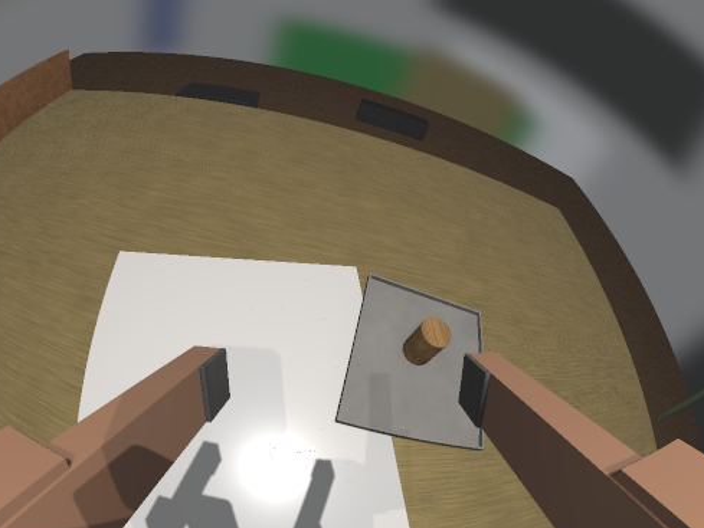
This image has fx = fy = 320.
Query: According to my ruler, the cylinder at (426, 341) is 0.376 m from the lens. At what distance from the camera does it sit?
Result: 0.376 m
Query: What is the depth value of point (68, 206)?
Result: About 0.398 m
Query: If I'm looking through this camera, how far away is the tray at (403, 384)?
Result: About 0.391 m
